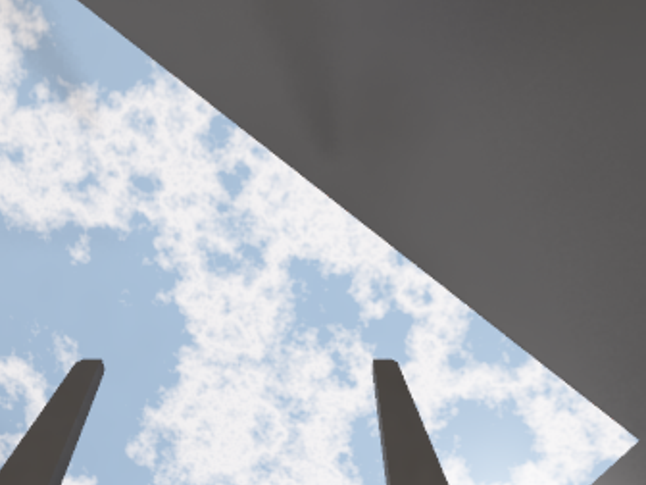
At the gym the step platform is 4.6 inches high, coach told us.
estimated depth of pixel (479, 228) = 7.2 inches
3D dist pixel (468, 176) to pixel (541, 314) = 2 inches
